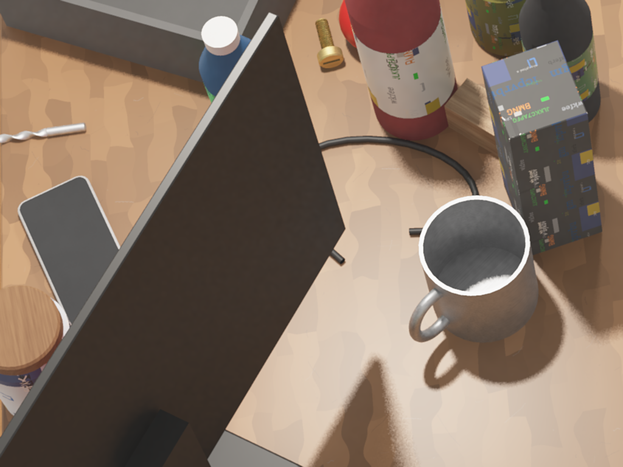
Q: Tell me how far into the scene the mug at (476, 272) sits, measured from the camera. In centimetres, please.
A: approx. 227 centimetres
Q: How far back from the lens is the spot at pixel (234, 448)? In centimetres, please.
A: approx. 222 centimetres
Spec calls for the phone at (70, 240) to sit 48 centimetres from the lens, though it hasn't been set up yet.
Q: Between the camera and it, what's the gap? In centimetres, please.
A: approx. 234 centimetres
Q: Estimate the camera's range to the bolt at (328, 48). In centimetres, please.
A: approx. 237 centimetres
